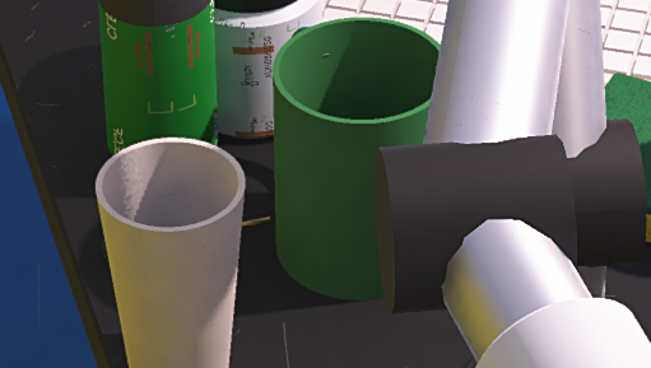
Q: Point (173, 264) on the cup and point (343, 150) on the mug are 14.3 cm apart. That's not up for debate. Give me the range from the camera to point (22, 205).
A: 335.5 cm
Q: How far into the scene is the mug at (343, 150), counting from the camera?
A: 190.3 cm
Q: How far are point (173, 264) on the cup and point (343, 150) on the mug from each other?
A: 14.3 cm
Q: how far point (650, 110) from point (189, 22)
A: 32.3 cm
